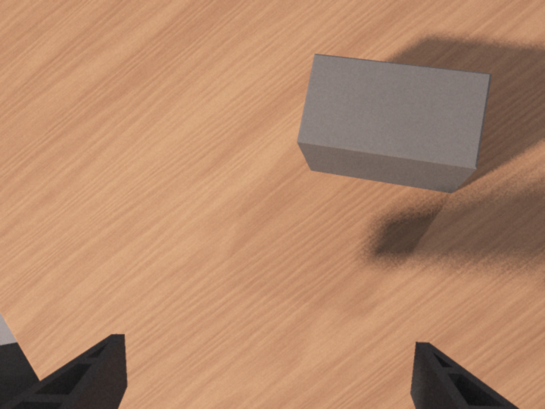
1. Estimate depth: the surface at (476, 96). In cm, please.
16.1
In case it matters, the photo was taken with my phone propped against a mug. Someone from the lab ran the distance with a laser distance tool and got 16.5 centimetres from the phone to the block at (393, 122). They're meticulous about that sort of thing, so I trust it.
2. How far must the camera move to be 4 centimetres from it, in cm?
12.5
